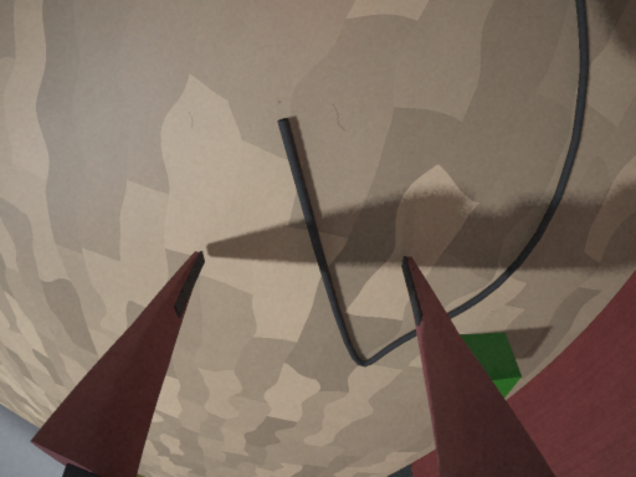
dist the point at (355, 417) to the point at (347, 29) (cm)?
28.1 cm
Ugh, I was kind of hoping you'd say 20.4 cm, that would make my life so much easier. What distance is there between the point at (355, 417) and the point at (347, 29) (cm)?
28.1 cm
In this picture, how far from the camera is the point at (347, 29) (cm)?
9.9 cm
